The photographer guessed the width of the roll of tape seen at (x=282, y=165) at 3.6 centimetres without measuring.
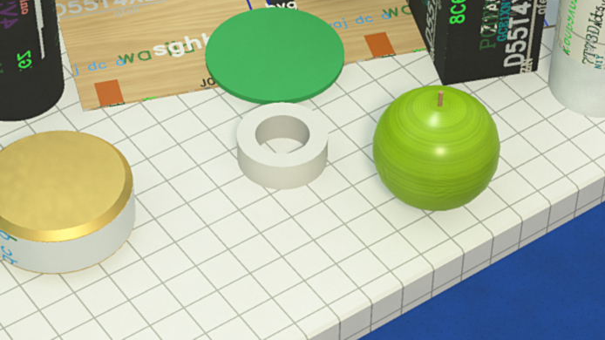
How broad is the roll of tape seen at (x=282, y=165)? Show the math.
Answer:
Distance ≈ 103.5 cm
Opposite edges: (237, 146), (327, 146)
Size in pixels = 327 - 237 = 90 px
Focal length ≈ 1790 px
Physical size = distance * size in pixels / focal length = 103.5 * 90 / 1790 = 5.2 cm
